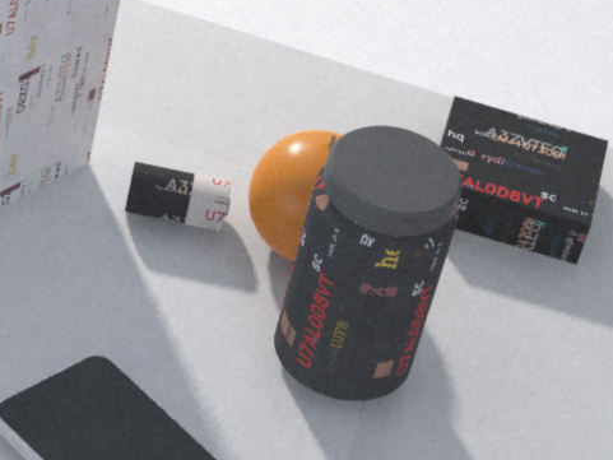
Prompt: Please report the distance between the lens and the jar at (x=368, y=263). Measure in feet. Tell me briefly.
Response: Relative to the camera, the jar at (x=368, y=263) sits at a depth of 4.2 ft.

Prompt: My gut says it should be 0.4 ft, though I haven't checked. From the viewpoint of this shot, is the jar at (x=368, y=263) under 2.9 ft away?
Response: No.

